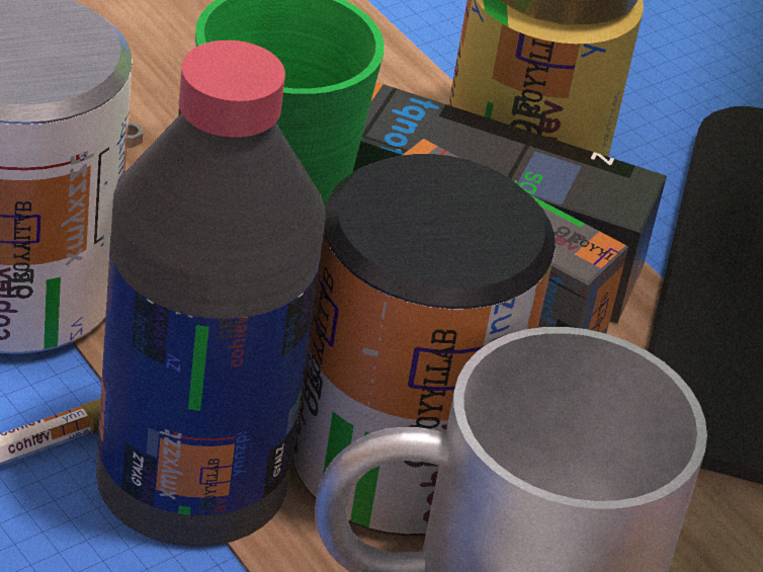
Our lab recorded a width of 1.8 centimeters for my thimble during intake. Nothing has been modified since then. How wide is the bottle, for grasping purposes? 6.3 centimeters
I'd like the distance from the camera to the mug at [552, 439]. 70 centimeters
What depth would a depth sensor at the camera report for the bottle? 64.2 centimeters
